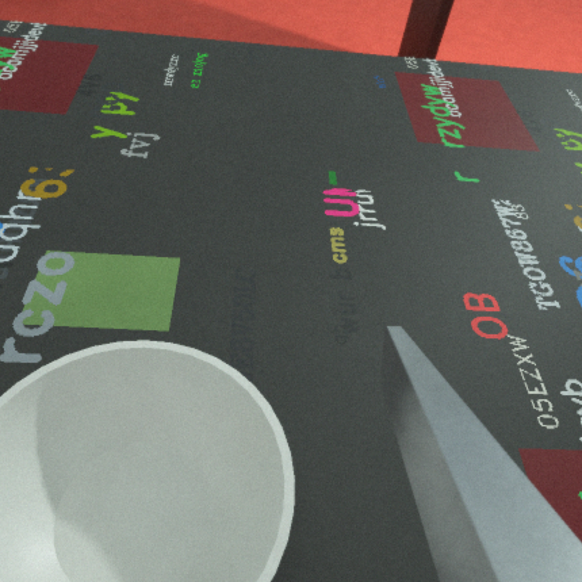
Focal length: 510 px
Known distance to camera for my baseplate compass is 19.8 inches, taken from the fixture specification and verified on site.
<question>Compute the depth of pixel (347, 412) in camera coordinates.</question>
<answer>8 inches.</answer>
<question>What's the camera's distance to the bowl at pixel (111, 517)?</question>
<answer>6.4 inches.</answer>
